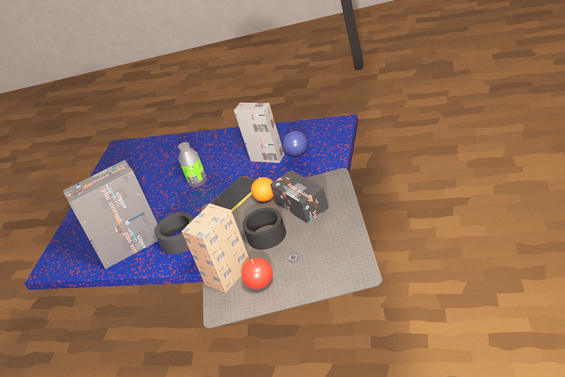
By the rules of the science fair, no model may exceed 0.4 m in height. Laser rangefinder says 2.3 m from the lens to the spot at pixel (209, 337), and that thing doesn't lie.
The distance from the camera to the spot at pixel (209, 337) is 2.3 m.
